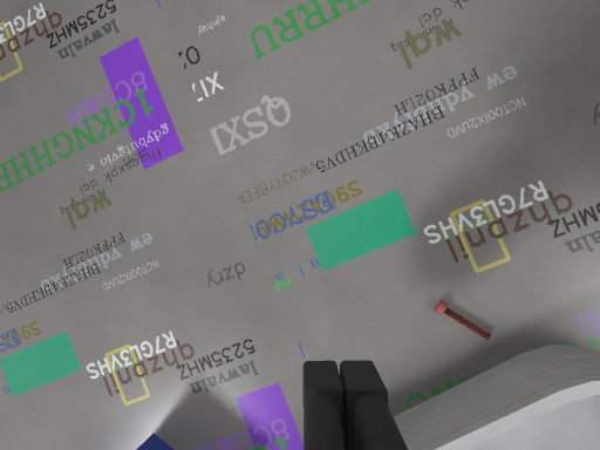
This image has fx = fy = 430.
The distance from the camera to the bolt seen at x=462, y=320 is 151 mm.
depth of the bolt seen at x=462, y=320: 151 mm
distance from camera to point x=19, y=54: 187 mm
